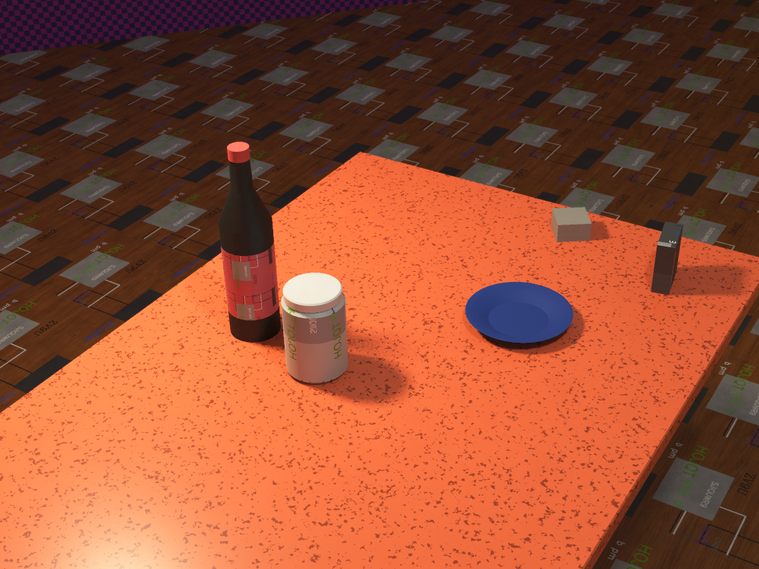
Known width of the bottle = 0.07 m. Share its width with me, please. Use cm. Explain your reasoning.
Actual span ≈ 7.0 cm, as given
No estimate is needed, so the answer is 7.0 cm.
